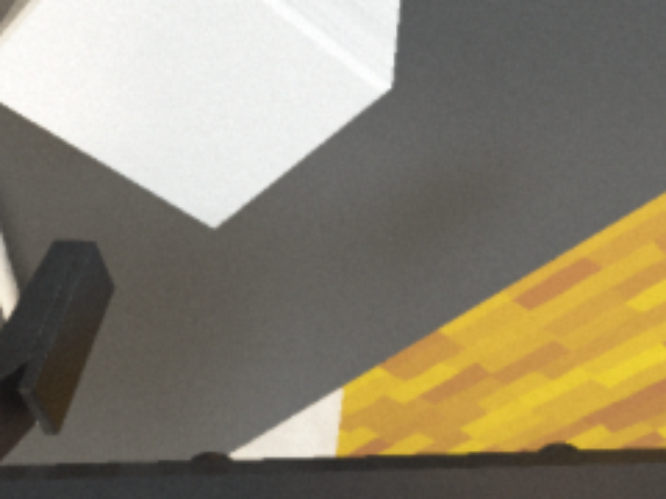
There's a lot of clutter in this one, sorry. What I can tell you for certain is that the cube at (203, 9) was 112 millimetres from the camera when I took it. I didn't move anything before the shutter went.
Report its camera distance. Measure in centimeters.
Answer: 11.2
